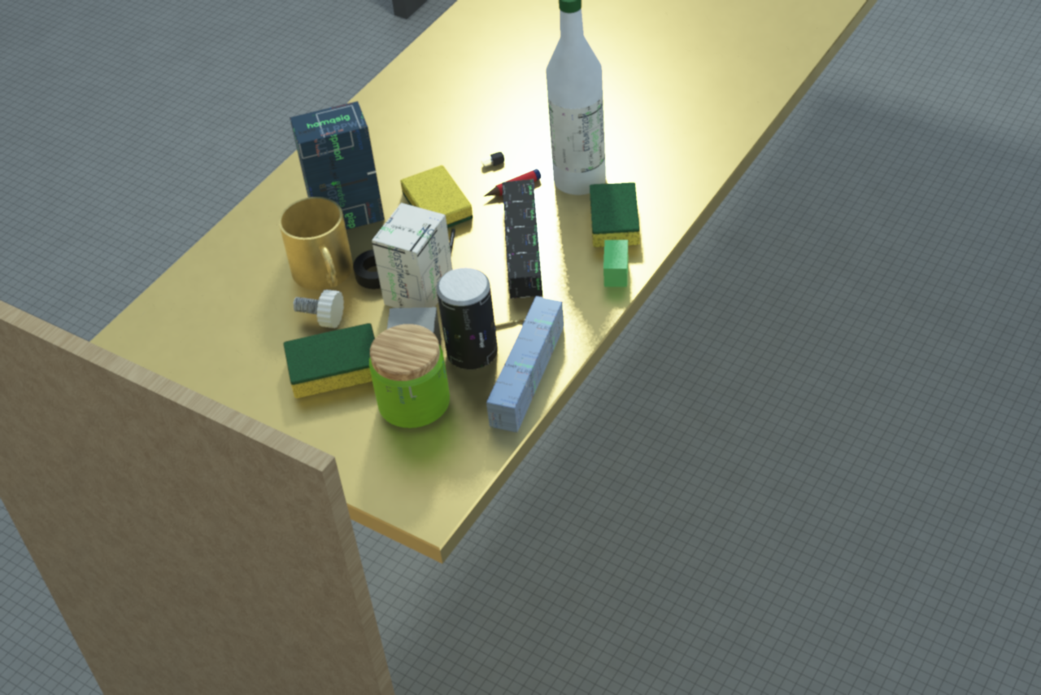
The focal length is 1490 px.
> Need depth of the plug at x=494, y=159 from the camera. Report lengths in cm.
214 cm.
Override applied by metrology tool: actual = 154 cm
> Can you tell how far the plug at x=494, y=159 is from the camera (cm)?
154 cm.
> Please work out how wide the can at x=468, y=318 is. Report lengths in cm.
5 cm.
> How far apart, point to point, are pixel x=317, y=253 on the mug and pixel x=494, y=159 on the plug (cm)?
24 cm.
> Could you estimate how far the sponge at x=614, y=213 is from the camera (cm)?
145 cm.
